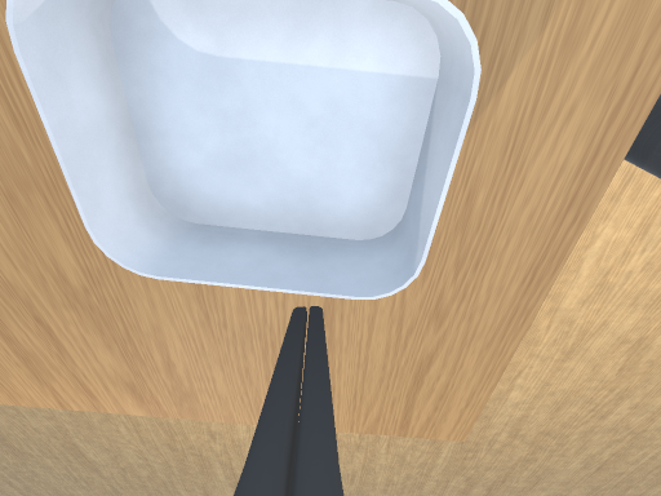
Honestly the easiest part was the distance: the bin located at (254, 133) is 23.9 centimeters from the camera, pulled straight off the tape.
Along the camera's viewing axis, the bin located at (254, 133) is 23.9 centimeters out.
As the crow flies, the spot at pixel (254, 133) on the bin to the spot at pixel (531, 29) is 18.5 centimeters.
